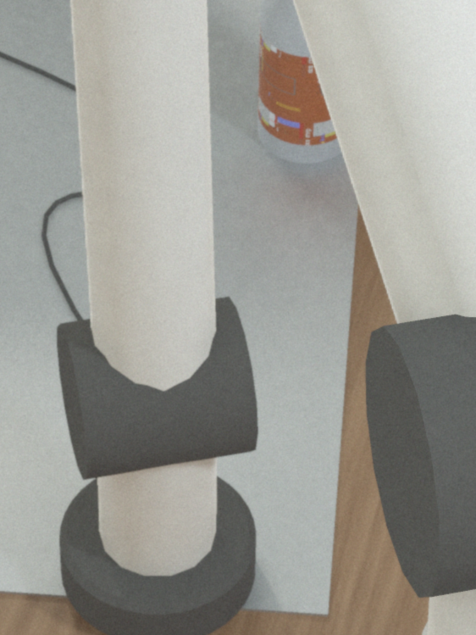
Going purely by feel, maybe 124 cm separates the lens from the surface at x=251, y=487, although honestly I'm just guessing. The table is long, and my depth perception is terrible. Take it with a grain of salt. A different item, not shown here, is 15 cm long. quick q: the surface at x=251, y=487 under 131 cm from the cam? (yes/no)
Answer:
No
